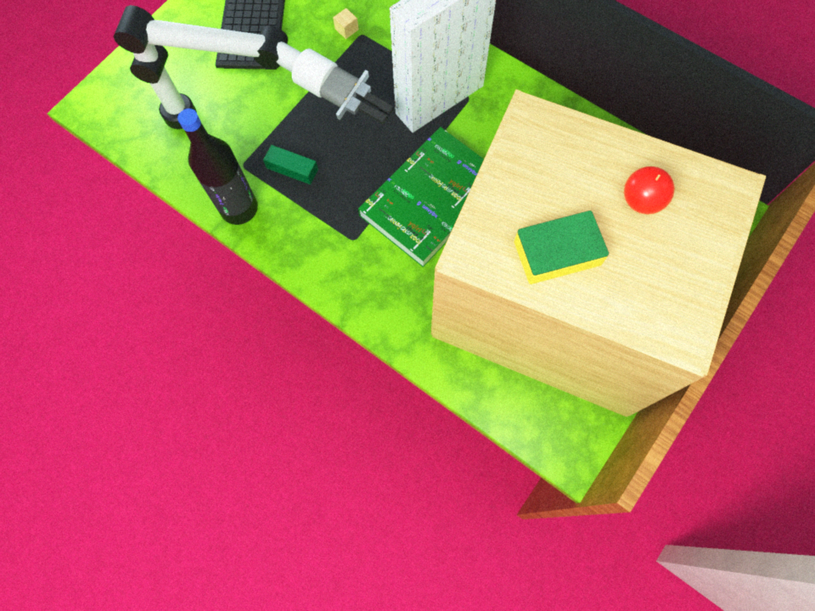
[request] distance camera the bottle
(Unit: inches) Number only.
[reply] 43.3
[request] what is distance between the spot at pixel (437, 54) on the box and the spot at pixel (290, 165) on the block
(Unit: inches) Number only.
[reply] 13.7
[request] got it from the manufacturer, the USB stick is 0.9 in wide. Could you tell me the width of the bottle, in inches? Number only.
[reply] 2.9
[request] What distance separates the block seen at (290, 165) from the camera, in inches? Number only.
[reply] 50.3
